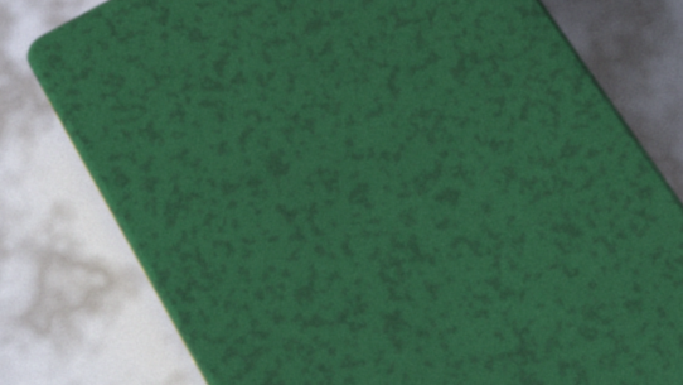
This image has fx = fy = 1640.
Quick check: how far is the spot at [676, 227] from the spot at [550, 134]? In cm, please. 2cm
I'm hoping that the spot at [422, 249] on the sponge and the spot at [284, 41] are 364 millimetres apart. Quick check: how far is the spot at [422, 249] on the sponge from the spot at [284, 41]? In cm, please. 3.5cm
